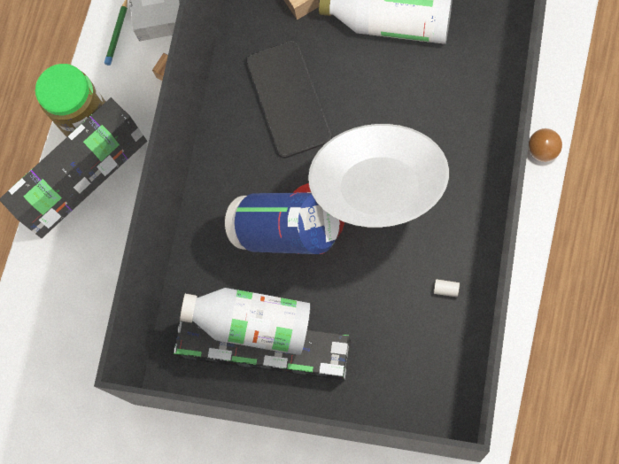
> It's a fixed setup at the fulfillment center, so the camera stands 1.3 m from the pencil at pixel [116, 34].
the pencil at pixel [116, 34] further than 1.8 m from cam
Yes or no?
No.
